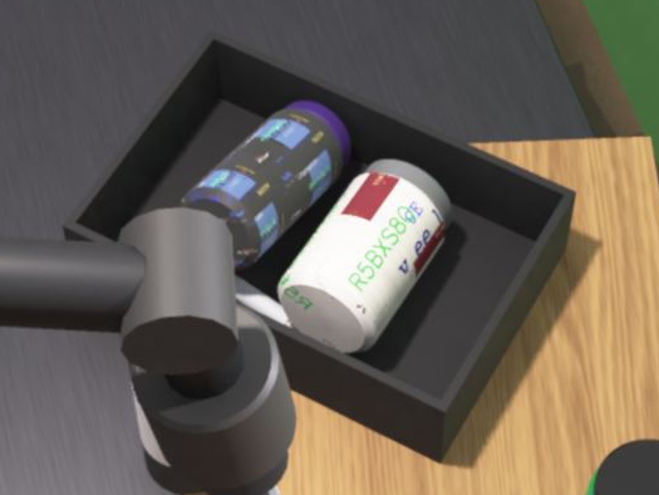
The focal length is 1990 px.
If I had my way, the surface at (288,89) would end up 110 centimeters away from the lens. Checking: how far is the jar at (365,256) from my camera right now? approximately 135.6 centimeters
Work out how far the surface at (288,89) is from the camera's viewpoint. approximately 147.3 centimeters
